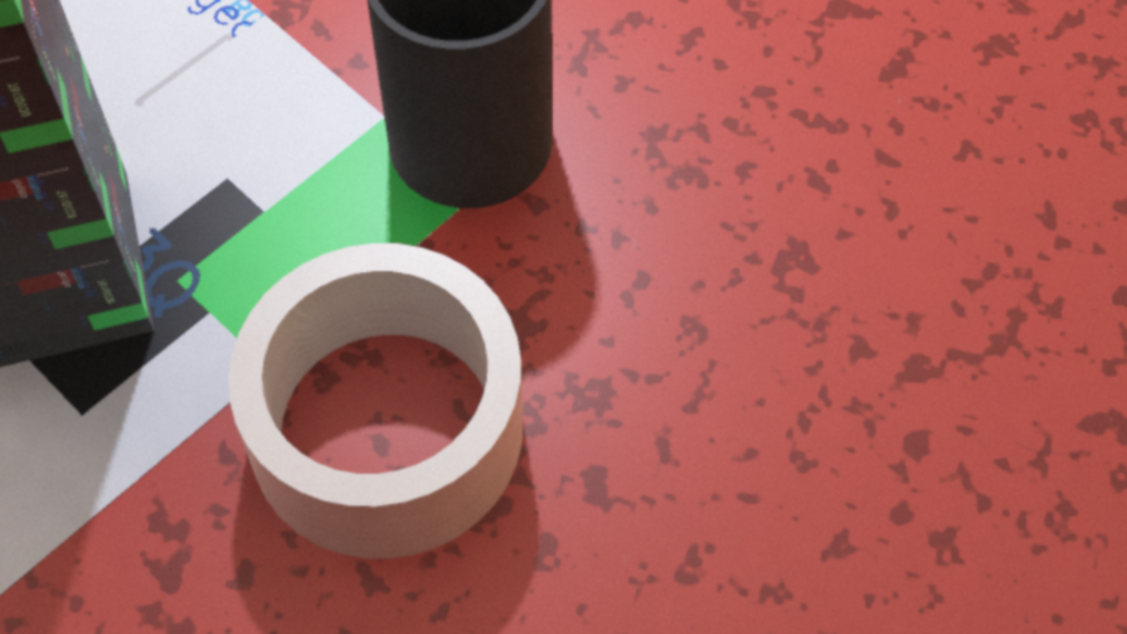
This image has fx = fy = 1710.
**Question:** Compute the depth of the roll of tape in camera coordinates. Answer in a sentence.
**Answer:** The roll of tape has a depth from the camera of 0.617 m.

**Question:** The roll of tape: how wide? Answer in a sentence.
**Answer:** Edge to edge, the roll of tape spans 0.095 m.

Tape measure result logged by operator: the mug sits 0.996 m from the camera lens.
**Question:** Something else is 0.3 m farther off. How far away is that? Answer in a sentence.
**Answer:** That comes to 1.296 m.

